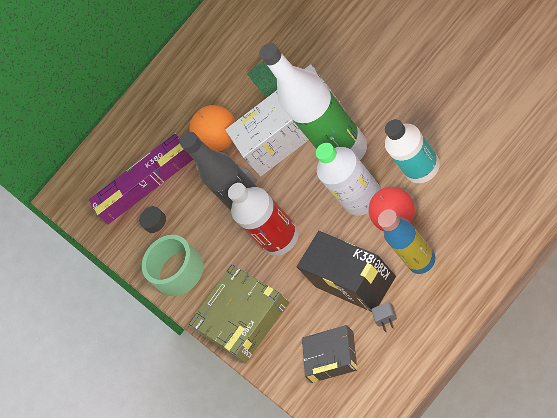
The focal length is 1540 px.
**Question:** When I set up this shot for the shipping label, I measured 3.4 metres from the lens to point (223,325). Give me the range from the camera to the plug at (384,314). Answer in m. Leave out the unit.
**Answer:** 3.3

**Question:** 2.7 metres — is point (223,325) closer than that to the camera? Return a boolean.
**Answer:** False

